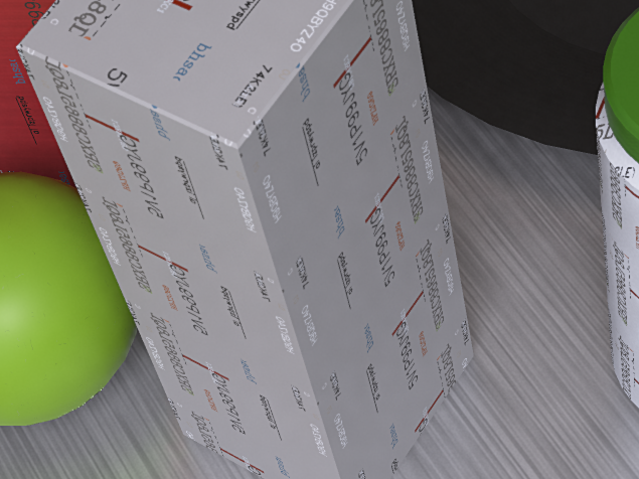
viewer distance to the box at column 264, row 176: 19.2 inches.
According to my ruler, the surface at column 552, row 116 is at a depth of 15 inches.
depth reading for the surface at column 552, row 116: 15 inches.
